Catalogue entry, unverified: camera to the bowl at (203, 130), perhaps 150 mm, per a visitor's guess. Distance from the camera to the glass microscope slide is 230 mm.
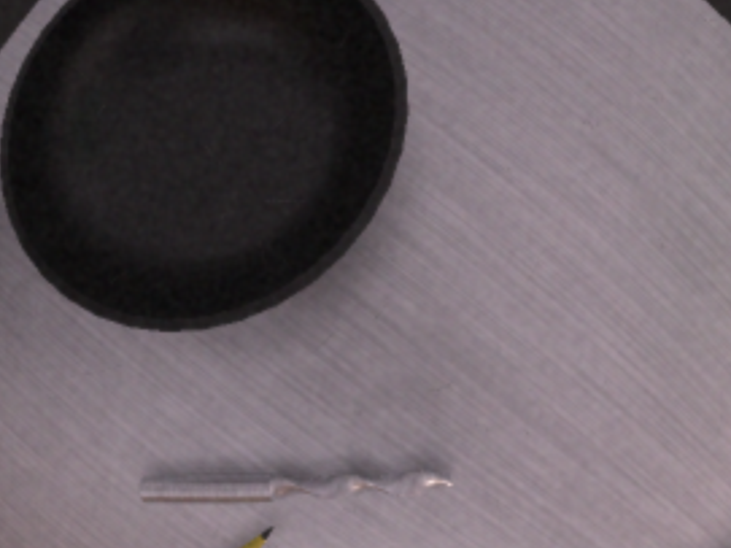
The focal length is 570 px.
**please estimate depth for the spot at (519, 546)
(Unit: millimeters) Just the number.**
162

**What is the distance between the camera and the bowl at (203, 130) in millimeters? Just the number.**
166

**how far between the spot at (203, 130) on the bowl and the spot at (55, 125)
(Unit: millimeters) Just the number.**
46

